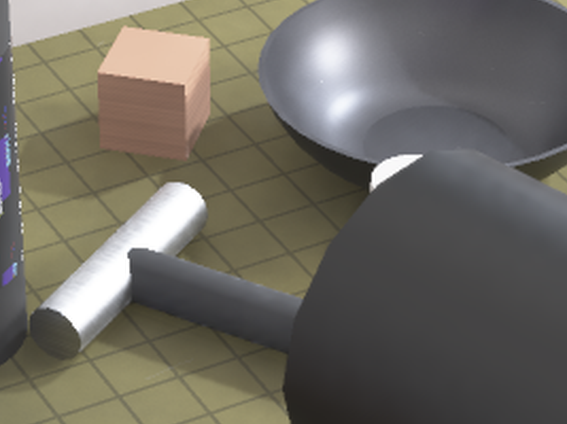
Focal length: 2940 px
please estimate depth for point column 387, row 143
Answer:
55.7 inches from the camera.
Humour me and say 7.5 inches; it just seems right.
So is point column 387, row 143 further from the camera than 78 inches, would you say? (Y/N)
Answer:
N
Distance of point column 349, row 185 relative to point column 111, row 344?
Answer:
Just about 6.4 inches.
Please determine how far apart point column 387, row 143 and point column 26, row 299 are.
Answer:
It's about 8.1 inches.
